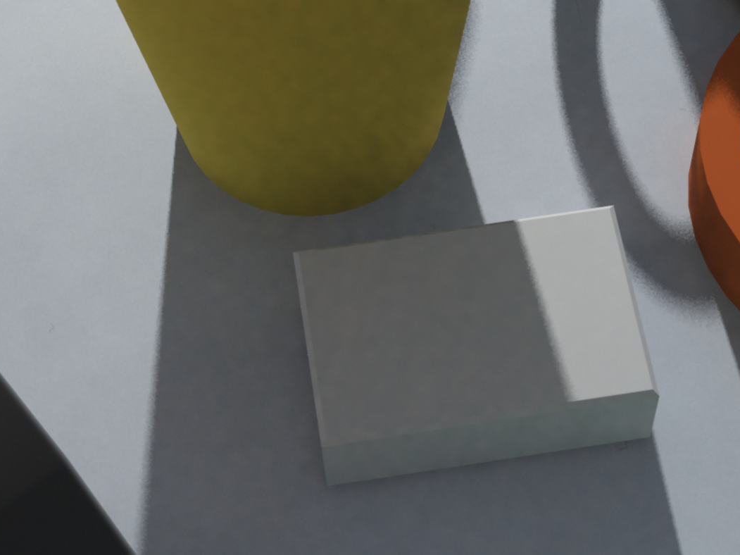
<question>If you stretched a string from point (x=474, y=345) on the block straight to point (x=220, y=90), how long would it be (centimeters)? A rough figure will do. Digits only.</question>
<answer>7</answer>
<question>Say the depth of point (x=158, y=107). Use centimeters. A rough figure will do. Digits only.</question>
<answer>46</answer>
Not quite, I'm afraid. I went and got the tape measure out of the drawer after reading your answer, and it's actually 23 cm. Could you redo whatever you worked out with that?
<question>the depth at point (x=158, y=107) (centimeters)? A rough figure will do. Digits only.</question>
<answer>23</answer>
